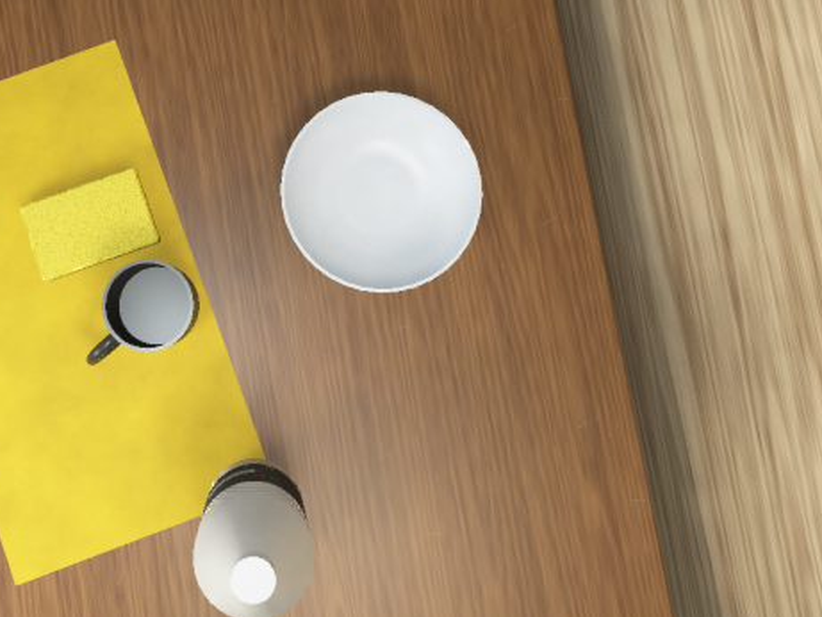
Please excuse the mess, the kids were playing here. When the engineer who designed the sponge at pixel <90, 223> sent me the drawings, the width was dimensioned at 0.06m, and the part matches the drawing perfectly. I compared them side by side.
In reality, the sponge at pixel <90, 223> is 0.06m wide.
